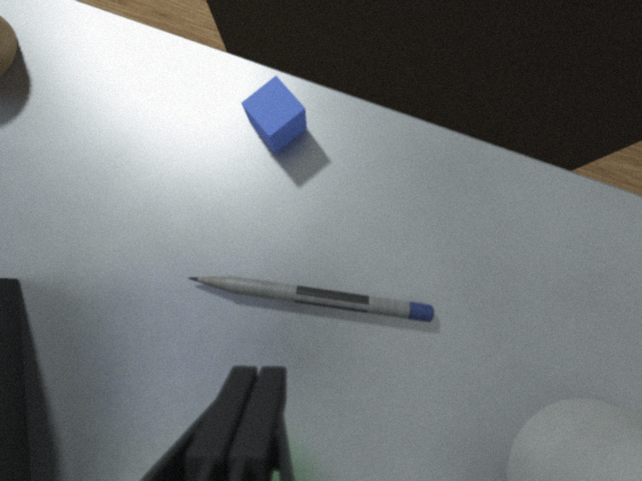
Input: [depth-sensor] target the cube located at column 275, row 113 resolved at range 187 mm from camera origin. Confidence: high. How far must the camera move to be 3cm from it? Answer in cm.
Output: 15.7cm
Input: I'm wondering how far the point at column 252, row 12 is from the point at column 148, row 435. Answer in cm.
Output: 68cm
